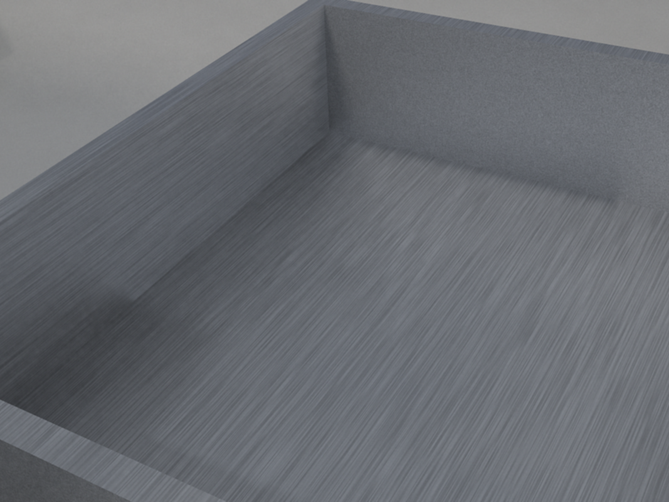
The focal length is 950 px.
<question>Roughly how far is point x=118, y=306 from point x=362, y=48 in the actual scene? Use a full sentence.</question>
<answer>Taking depth into account, point x=118, y=306 and point x=362, y=48 are 5.3 inches apart.</answer>
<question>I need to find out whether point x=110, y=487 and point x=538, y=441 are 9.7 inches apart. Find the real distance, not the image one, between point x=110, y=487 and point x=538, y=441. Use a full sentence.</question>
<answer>The vector from point x=110, y=487 to point x=538, y=441 has a length of 4.7 inches.</answer>
